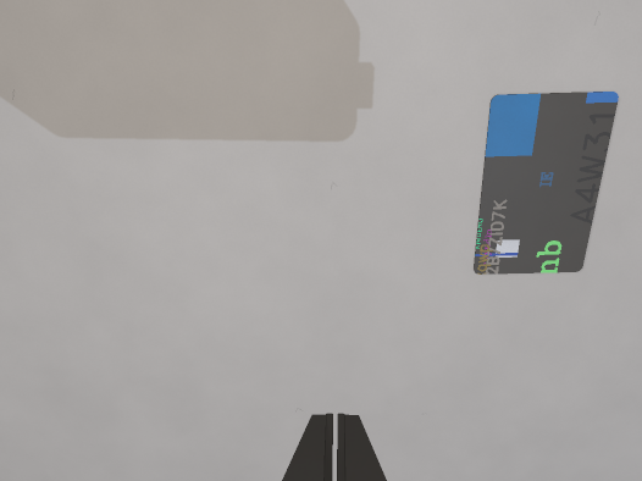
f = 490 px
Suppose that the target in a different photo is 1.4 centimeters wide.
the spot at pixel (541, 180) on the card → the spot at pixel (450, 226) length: 5 centimeters.
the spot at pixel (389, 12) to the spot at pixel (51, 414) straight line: 28 centimeters.
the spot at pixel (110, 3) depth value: 20 centimeters.
